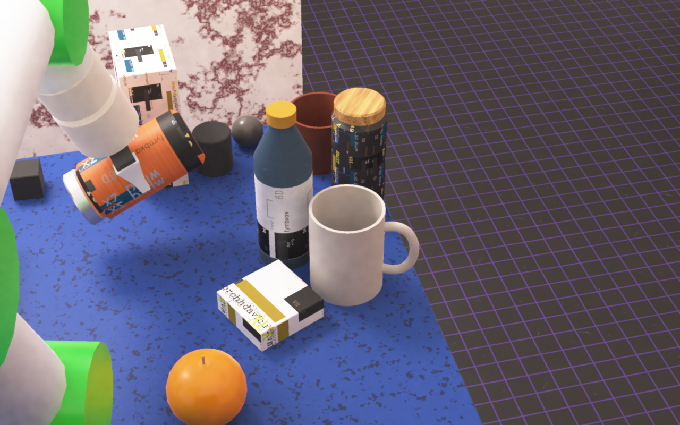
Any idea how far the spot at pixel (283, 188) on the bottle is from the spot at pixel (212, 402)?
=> approx. 24 cm
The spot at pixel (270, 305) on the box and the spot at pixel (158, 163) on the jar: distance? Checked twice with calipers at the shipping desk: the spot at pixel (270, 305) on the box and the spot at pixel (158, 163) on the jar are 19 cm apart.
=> 19 cm
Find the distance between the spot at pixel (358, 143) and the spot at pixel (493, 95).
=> approx. 145 cm
